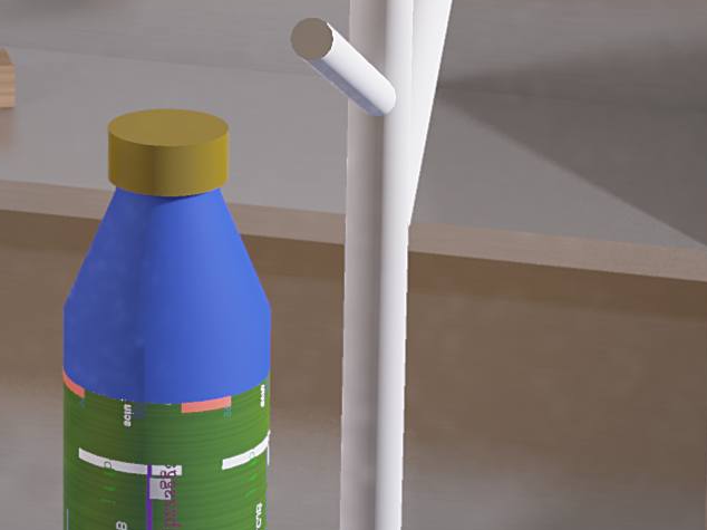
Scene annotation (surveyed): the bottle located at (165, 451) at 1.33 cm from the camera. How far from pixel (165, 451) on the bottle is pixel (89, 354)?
0.03m.
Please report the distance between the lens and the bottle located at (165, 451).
About 1.33m, going by the photo. Is 1.33 cm a typo?
